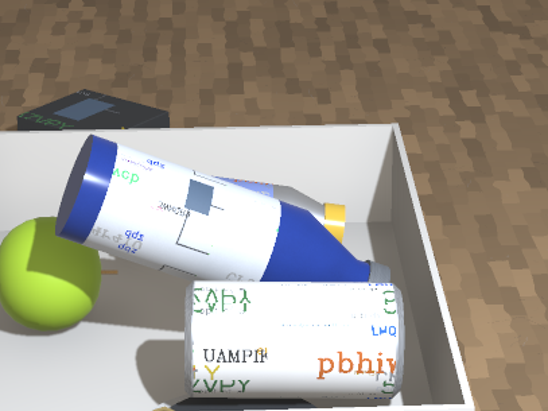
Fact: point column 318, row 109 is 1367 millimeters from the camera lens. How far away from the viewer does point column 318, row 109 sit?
Depth: 1367 millimeters.
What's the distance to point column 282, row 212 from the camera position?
Depth: 981 millimeters.
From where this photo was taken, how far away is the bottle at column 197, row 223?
961 millimeters from the camera.
